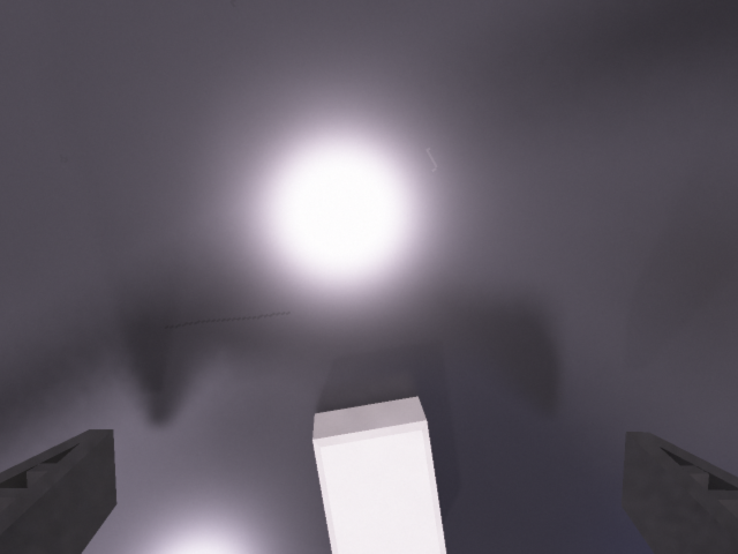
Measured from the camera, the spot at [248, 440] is 15.2 centimetres away.
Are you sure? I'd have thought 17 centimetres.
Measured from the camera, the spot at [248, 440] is 15.2 centimetres away.
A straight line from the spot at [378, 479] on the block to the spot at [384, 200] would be 5.4 centimetres long.
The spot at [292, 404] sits 15.1 centimetres from the camera.
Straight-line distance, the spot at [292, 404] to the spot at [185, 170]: 5.2 centimetres.
